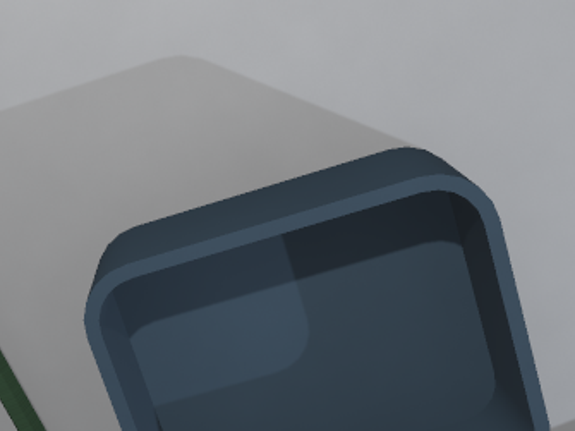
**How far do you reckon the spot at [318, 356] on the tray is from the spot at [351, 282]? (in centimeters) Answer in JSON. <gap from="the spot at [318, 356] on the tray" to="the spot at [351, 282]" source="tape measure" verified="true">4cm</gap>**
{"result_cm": 4}

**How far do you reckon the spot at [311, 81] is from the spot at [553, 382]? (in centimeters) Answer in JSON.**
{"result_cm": 19}

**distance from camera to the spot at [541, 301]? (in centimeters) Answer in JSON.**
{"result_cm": 41}

